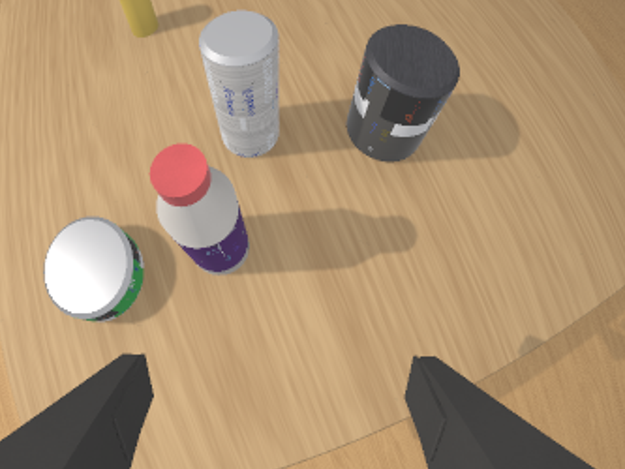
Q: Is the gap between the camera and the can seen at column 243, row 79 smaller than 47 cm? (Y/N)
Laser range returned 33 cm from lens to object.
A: Y
